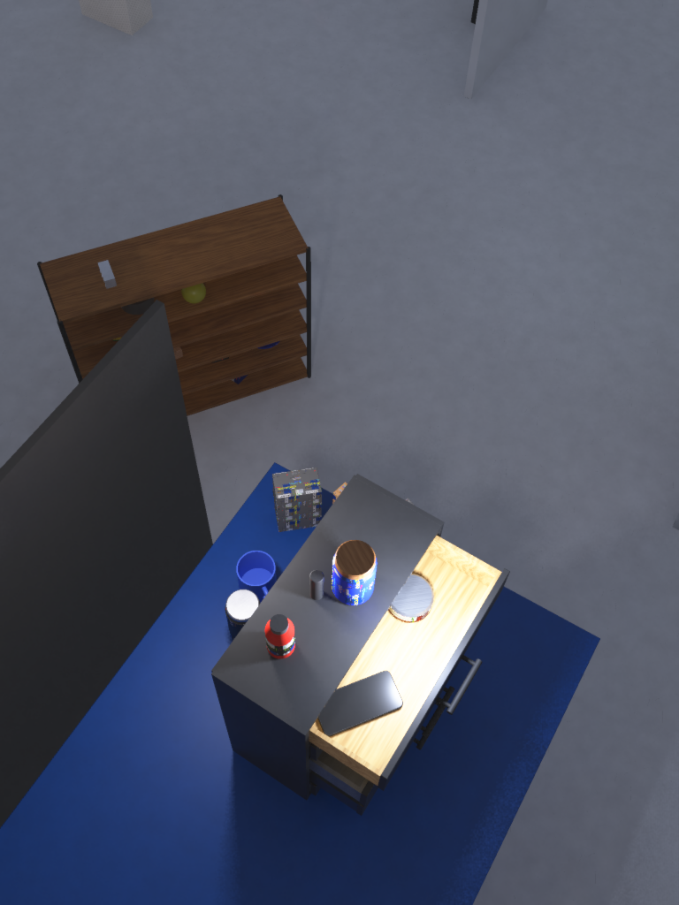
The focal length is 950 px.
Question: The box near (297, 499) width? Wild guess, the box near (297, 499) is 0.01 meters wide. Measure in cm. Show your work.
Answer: Distance from the camera ~ 214.0 cm
Edge pixels: (274, 503), (321, 496)
Apparent size = sqrt((321 - 274)**2 + (503 - 496)**2) = 48 px
Physical size = distance from the camera * apparent size / focal length = 214.0 * 48 / 950 = 10.8 cm
